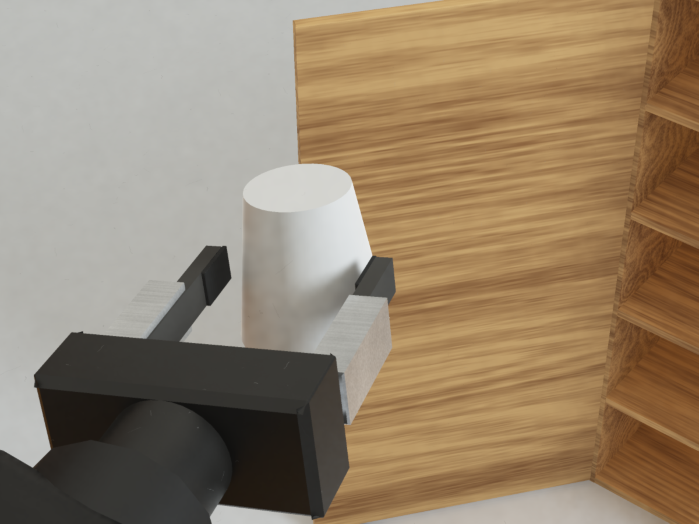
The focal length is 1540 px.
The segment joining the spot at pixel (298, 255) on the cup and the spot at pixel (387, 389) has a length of 42.5 in.
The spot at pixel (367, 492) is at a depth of 75.6 in.
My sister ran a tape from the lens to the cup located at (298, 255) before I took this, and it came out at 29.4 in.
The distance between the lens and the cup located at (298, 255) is 29.4 in.
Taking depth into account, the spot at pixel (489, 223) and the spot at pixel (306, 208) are 37.7 in apart.
